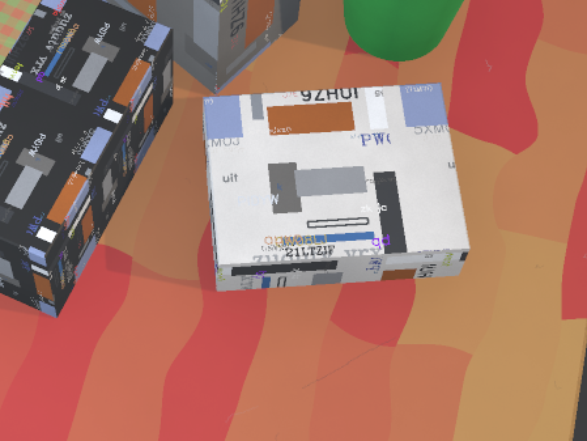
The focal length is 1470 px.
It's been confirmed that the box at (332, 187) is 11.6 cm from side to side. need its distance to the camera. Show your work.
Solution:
True span = 11.6 cm (your figure)
Edges: (208, 194), (457, 177)
Span in the image = sqrt((457 - 208)**2 + (194 - 177)**2) = 250 px
Distance from the camera = focal length * true span / span in the image = 1470 * 11.6 / 250 = 68.2 cm
